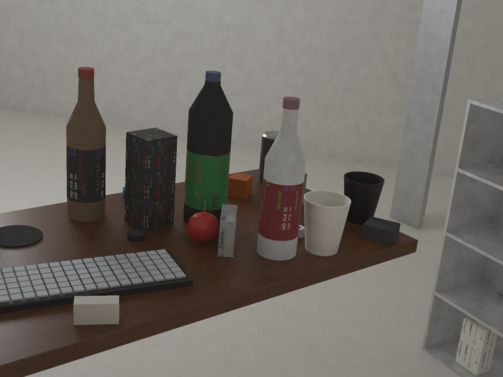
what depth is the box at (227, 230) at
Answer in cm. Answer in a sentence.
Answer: The camera is separated from the box at (227, 230) by 134 cm.
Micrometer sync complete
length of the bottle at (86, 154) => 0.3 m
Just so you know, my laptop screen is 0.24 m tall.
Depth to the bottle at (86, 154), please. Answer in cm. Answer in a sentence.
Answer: The bottle at (86, 154) sits 138 cm from the camera.
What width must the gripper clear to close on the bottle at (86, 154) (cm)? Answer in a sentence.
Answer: Measured across, the bottle at (86, 154) comes to 7 cm.
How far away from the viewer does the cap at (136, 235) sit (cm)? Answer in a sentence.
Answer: The camera is separated from the cap at (136, 235) by 136 cm.
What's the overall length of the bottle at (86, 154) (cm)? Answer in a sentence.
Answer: The span of the bottle at (86, 154) along its longest direction is 30 cm.
